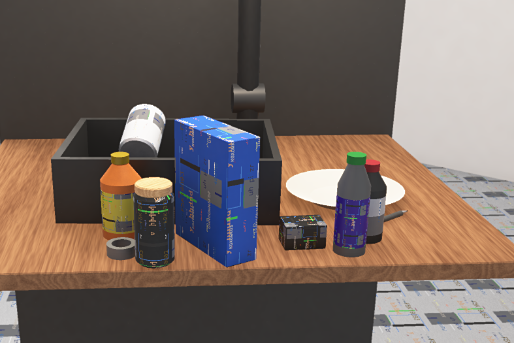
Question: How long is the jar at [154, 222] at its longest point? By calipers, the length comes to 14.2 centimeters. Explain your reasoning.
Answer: True span ~ 14.2 cm, as given
So the length is 14.2 cm.
